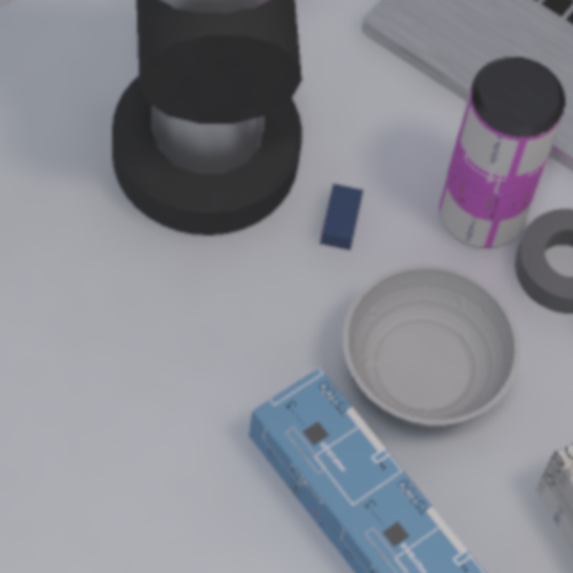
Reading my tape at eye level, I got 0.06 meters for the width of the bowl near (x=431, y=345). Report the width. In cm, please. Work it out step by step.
Actual size = 6.0 cm, as given
No estimate is needed, so the answer is 6.0 cm.
